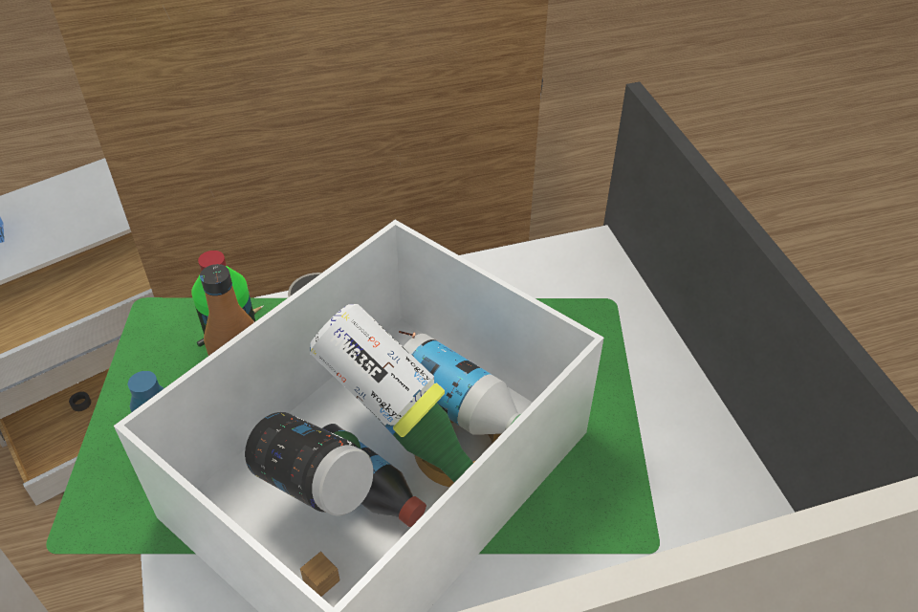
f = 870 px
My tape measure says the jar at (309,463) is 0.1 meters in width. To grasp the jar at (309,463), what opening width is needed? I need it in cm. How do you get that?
Actual span ≈ 10.0 cm (given)
So the width is 10.0 cm.
